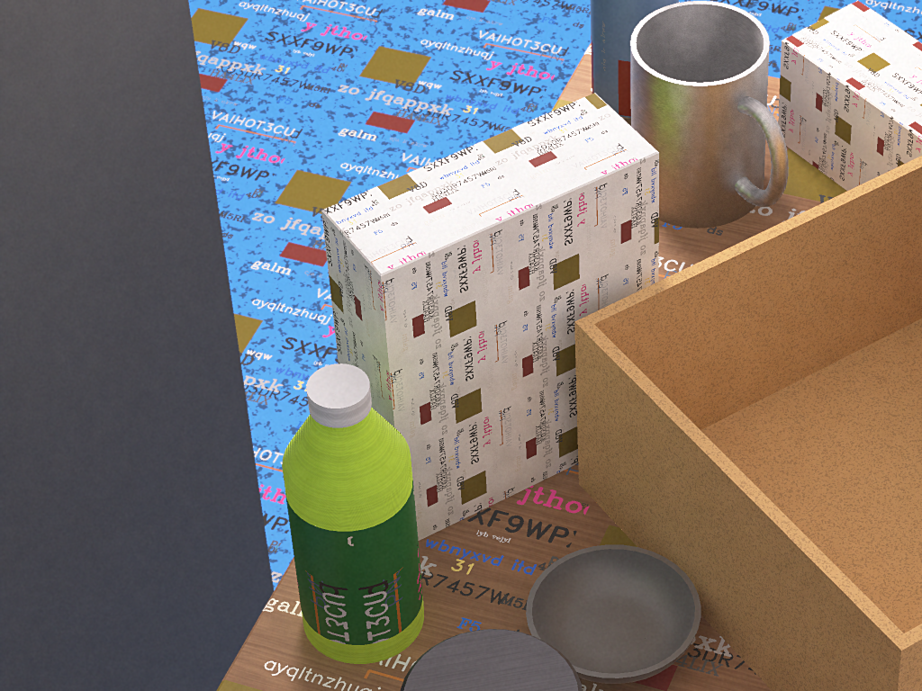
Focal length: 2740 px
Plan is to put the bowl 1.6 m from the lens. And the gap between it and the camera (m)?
1.4 m

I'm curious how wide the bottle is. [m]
0.06 m

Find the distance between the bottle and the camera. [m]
1.31 m

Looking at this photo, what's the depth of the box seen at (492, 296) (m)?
1.36 m

